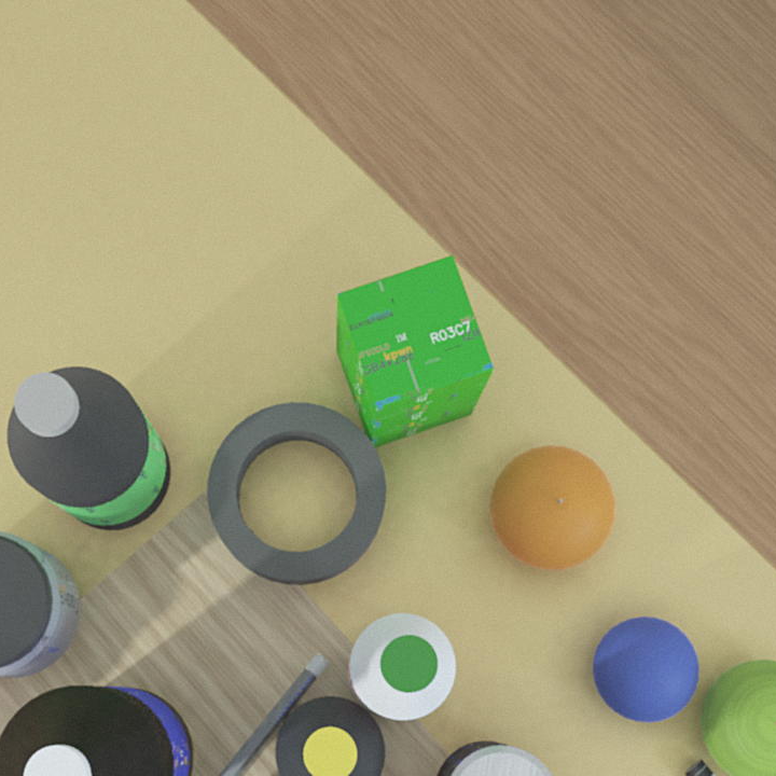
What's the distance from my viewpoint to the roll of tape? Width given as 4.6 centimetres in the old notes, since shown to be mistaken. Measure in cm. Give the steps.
Physical size ≈ 11.1 cm
Opposite edges: (207, 493), (385, 493)
Size in pixels = 385 - 207 = 178 px
Focal length ≈ 1910 px
Distance = focal length × physical size / size in pixels = 1910 × 11.1 / 178 = 119.1 cm
